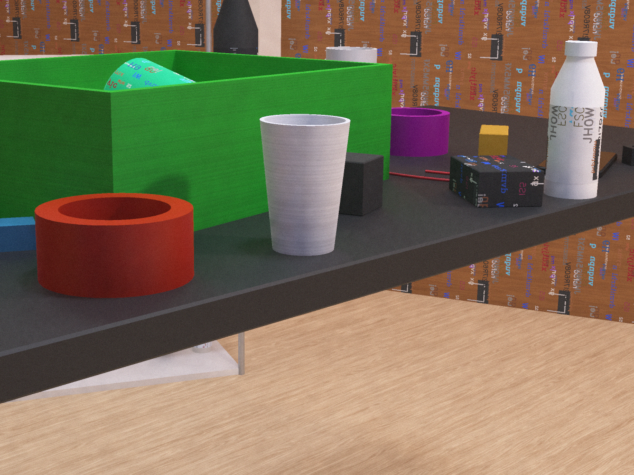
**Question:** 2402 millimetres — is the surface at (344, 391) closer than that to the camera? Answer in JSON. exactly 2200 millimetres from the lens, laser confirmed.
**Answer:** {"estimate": true}

